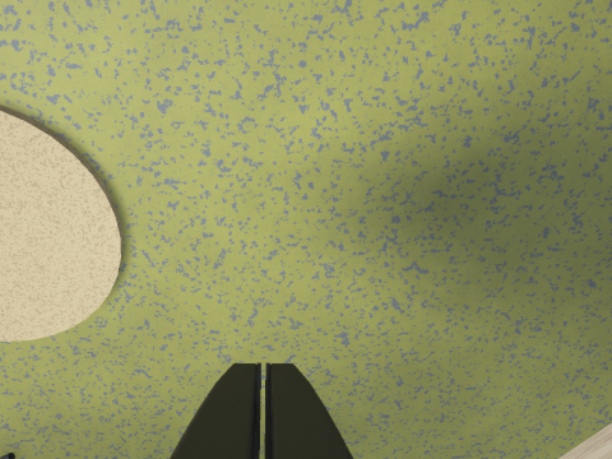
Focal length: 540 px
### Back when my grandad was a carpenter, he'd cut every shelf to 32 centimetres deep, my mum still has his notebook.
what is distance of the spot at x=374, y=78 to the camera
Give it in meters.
0.168 metres.

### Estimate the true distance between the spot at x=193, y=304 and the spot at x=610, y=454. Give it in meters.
1.704 metres.

